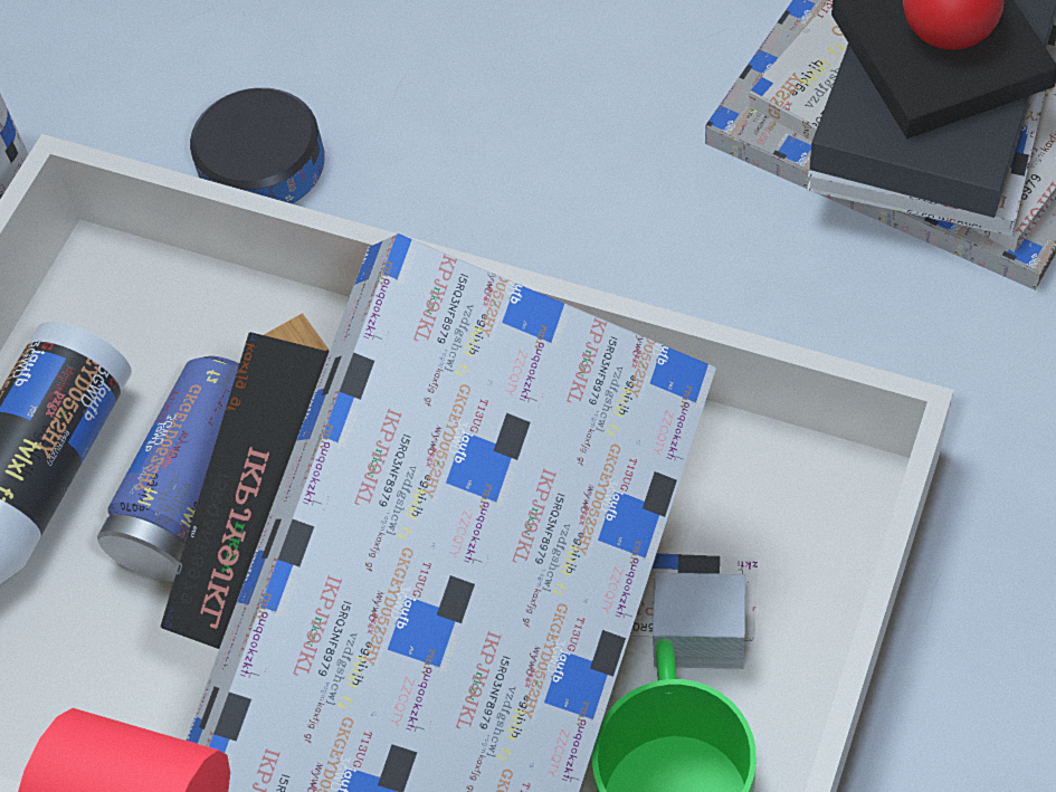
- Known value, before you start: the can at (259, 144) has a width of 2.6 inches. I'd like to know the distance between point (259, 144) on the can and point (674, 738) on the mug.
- ~14.3 inches
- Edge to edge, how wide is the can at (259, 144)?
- 2.6 inches
